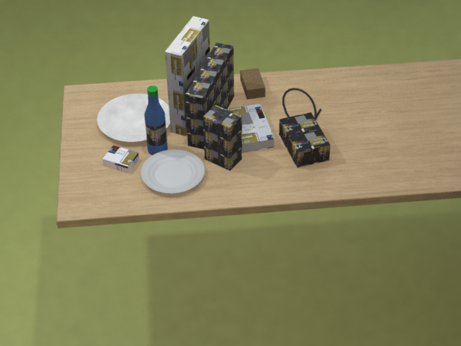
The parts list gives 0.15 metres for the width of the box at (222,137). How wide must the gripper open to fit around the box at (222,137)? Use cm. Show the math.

Actual span = 15.0 cm (given)
No estimate is needed, so the answer is 15.0 cm.
